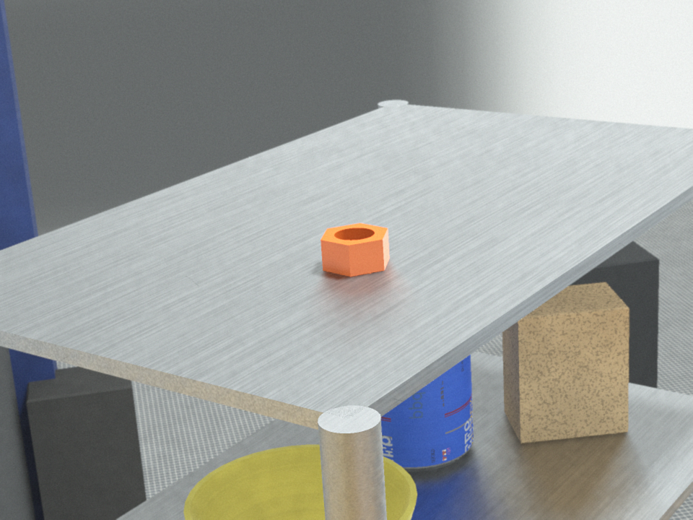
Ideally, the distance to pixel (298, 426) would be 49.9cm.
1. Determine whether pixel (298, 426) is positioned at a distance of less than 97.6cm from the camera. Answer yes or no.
yes
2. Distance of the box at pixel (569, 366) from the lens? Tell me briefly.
It's roughly 71.8cm from the lens.
